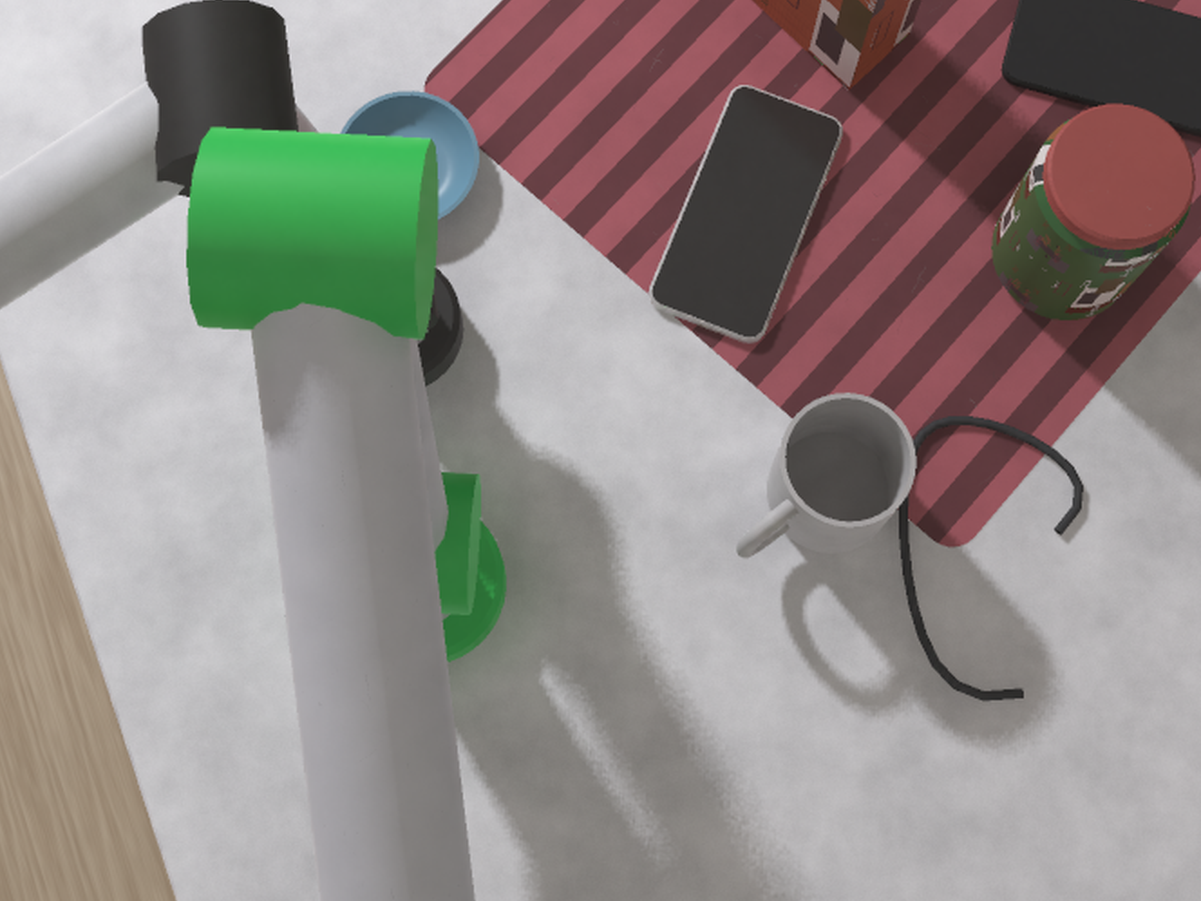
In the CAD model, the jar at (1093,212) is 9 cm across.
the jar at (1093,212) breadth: 9 cm
